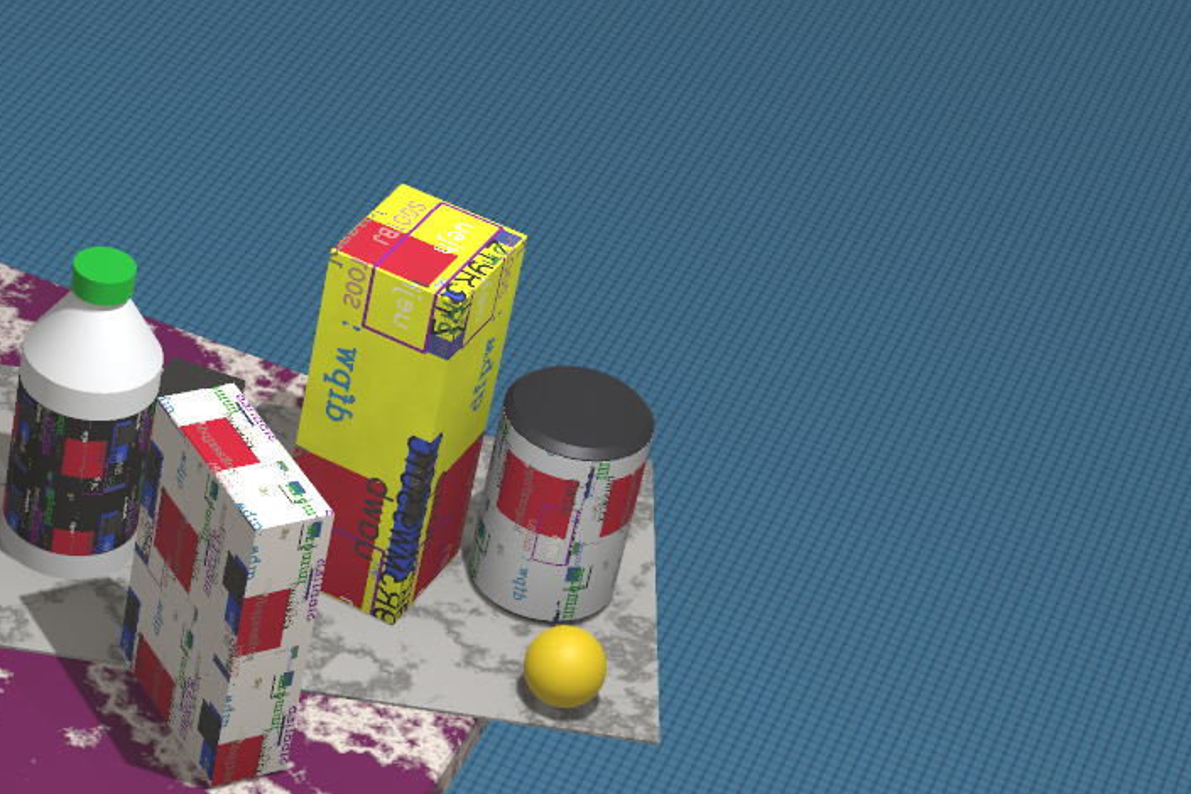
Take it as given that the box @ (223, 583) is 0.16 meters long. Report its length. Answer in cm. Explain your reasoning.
Physical span = 16.0 cm, as given
Answer: 16.0 cm
